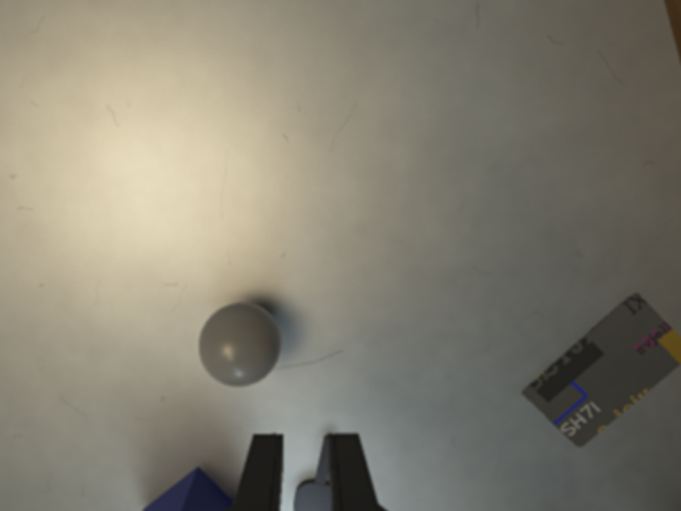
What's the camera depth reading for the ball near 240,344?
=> 18.8 cm
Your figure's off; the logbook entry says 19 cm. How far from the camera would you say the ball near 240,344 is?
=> 19 cm
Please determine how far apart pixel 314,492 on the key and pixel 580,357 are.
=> 17.9 cm
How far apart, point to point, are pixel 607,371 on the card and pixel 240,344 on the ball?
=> 21.5 cm
